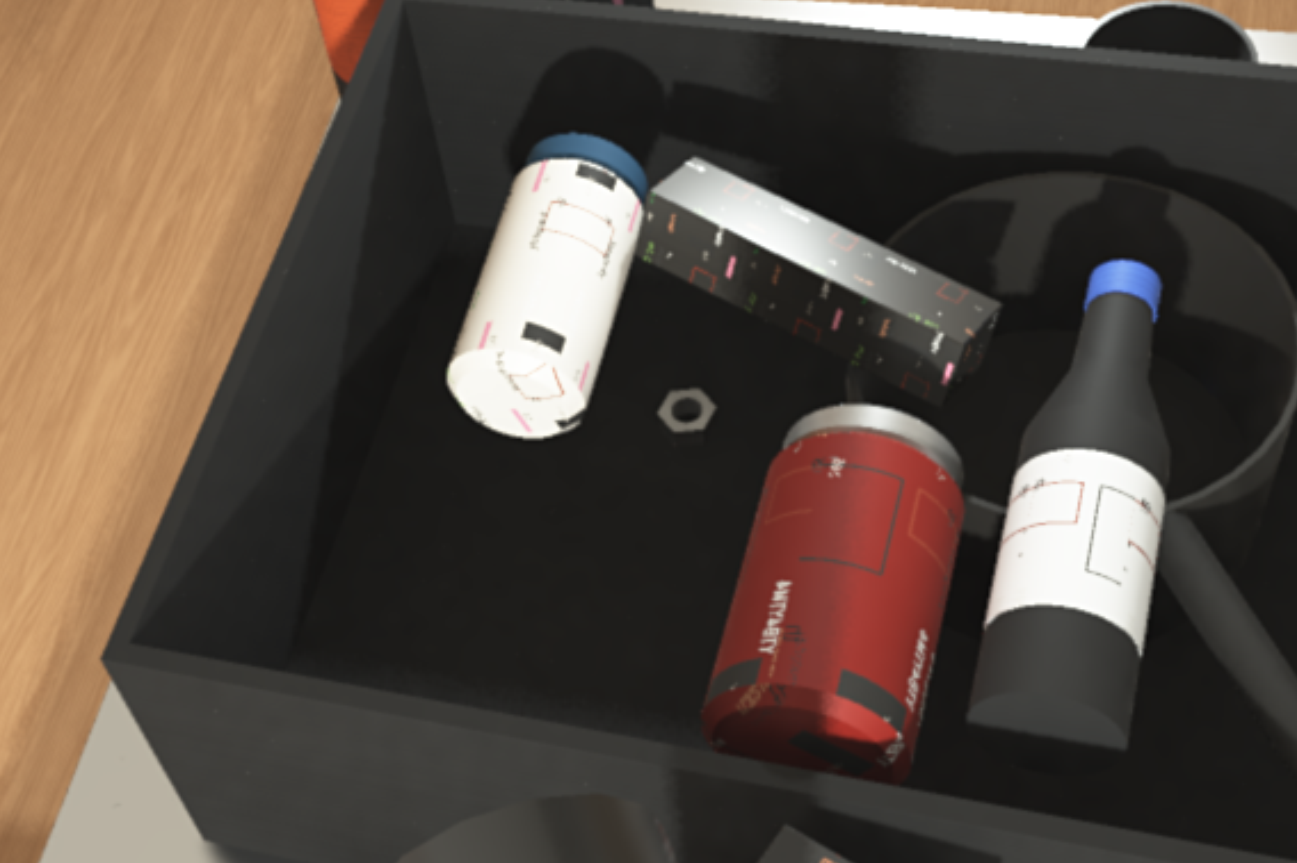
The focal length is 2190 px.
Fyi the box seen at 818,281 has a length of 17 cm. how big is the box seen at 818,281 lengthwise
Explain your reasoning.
Actual size = 17.0 cm (given)
Answer: 17.0 cm
